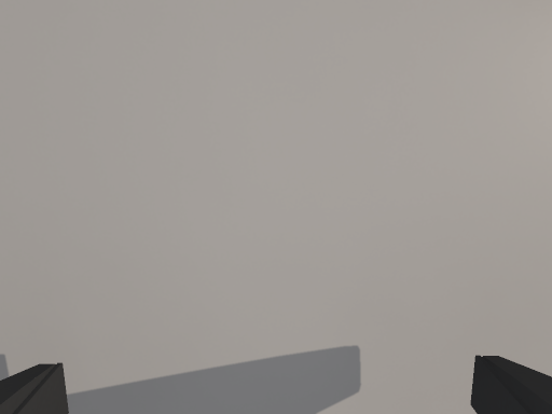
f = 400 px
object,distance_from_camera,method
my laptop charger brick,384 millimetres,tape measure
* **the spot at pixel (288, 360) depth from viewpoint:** 103 millimetres
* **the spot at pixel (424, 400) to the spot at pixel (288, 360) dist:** 39 millimetres
